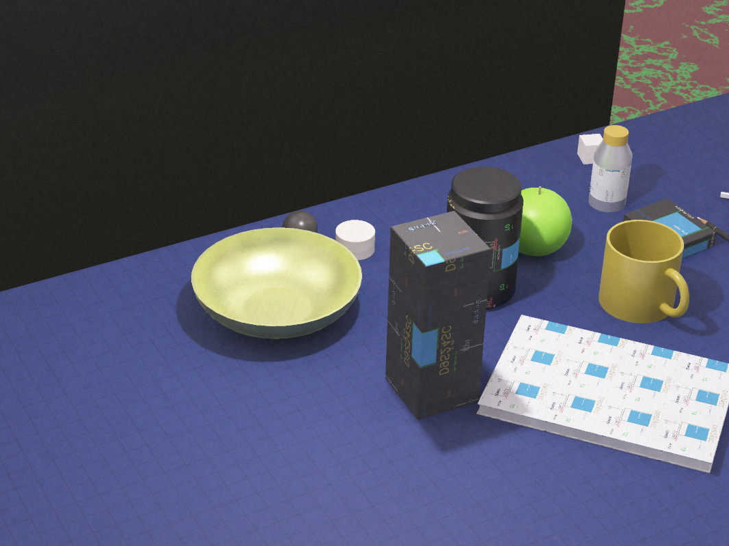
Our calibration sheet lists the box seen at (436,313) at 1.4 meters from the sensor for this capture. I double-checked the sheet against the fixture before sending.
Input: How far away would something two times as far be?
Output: 2.8 meters
